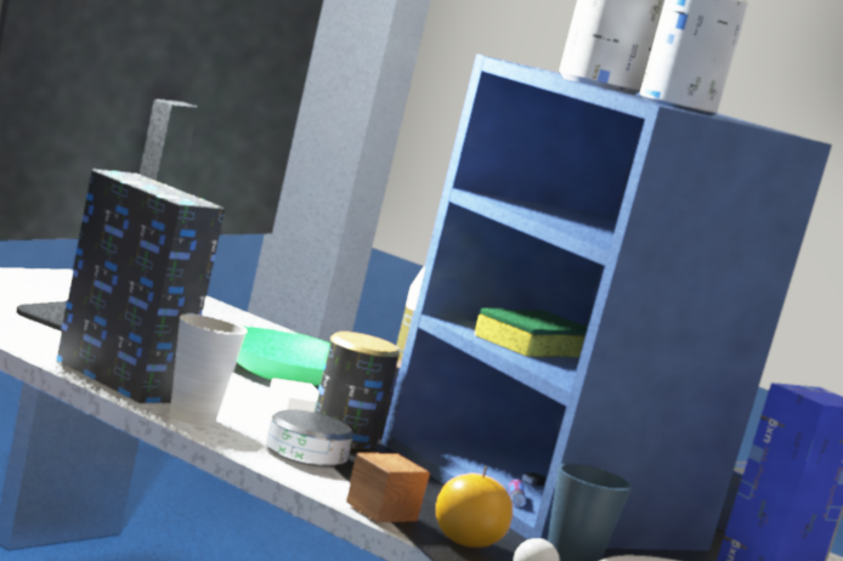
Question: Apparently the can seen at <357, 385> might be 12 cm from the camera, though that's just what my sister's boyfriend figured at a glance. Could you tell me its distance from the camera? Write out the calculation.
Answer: Physical size ≈ 7.2 cm
Edges: (321, 383), (388, 399)
Size in pixels = √((388 - 321)² + (399 - 383)²) = 69 px
Focal length ≈ 1720 px
Depth = focal length × physical size / size in pixels = 1720 × 7.2 / 69 = 179.5 cm
